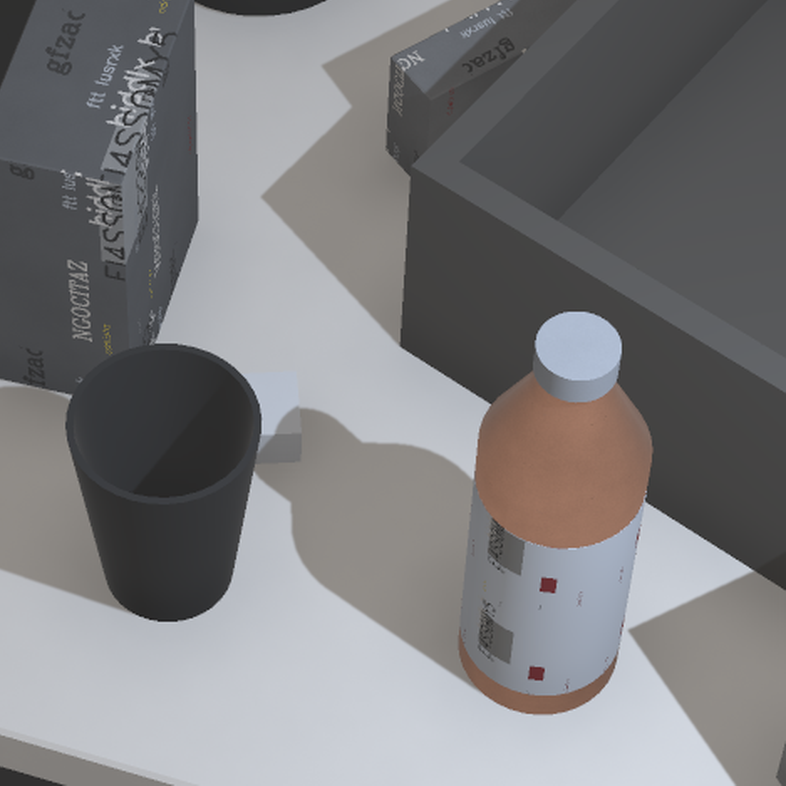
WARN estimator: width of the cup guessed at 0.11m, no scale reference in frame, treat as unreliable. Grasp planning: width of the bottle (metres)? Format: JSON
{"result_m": 0.062}

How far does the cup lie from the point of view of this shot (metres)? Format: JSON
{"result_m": 1.317}

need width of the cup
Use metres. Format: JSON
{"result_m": 0.07}

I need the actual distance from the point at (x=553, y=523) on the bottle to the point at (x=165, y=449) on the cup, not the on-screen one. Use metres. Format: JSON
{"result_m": 0.195}

